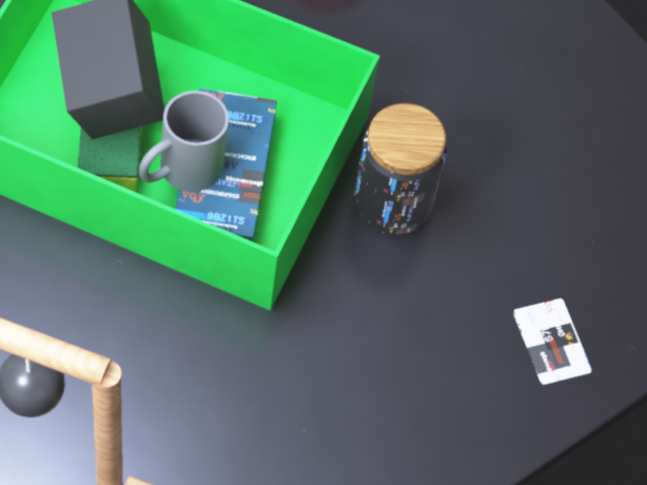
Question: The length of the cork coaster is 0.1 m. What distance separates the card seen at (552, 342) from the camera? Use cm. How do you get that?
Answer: True size ~ 8.3 cm
Endpoints: (537, 304), (566, 378)
Size in pixels = sqrt((566 - 537)**2 + (378 - 304)**2) = 79 px
Focal length ~ 2050 px
Distance from the camera = focal length * true size / size in pixels = 2050 * 8.3 / 79 = 215.4 cm
